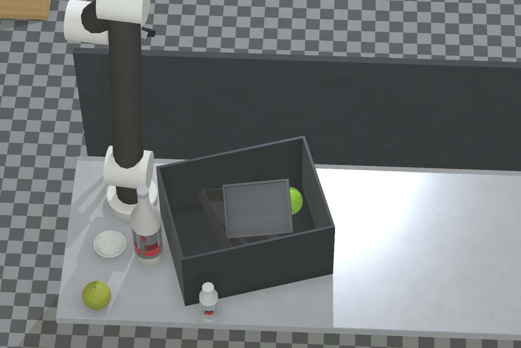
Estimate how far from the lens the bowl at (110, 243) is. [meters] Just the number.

4.77

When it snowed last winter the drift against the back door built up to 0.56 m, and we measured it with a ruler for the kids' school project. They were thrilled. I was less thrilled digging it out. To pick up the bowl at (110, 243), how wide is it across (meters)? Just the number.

0.09

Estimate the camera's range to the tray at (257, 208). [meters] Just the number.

4.59

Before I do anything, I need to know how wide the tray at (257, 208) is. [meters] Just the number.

0.17

